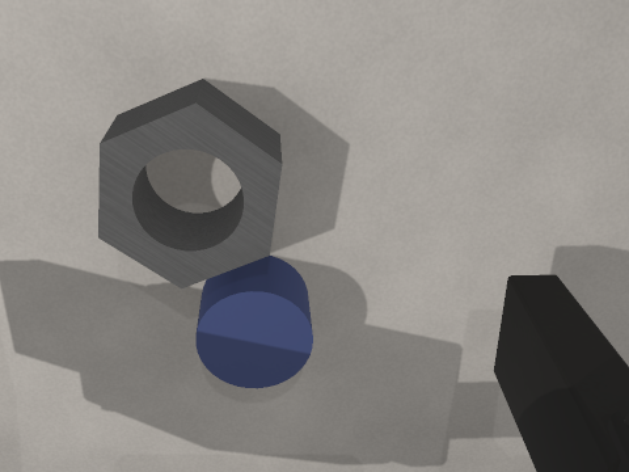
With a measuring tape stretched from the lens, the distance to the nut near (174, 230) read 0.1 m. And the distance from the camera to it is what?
The answer is 0.1 m.
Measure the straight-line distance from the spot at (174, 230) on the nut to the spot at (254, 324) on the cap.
I get 0.02 m.
